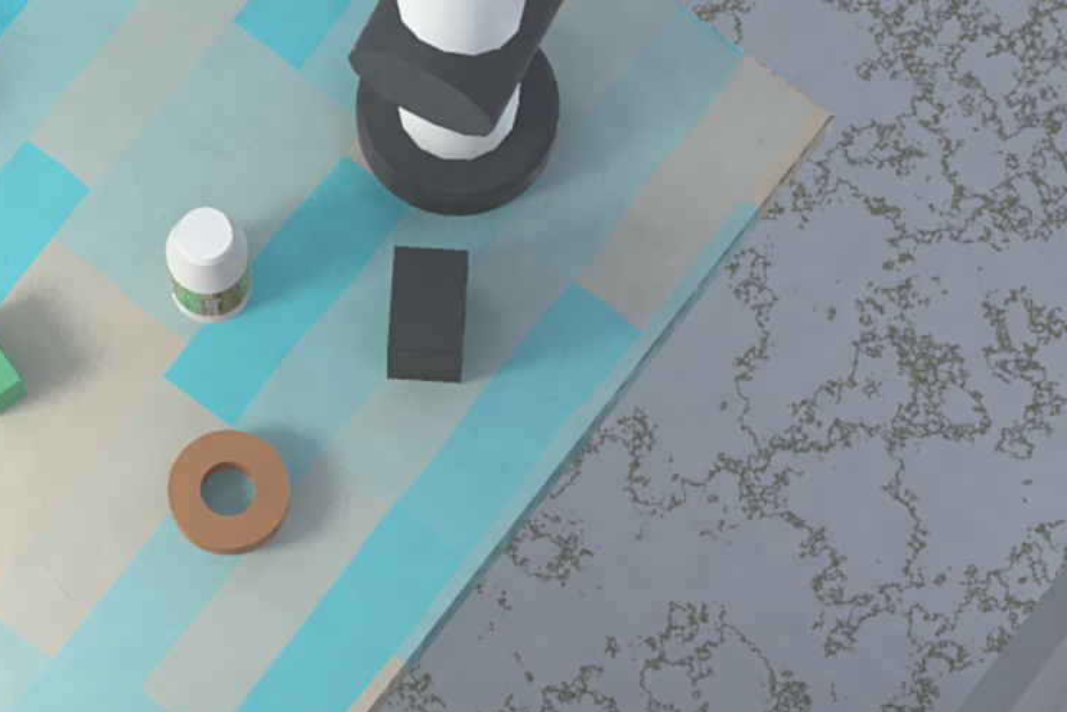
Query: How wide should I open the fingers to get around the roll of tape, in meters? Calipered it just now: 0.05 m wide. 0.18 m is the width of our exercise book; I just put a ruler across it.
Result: 0.05 m
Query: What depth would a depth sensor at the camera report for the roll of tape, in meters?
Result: around 2.15 m
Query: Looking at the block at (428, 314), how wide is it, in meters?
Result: around 0.03 m
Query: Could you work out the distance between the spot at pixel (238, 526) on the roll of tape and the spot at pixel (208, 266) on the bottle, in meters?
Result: around 0.11 m
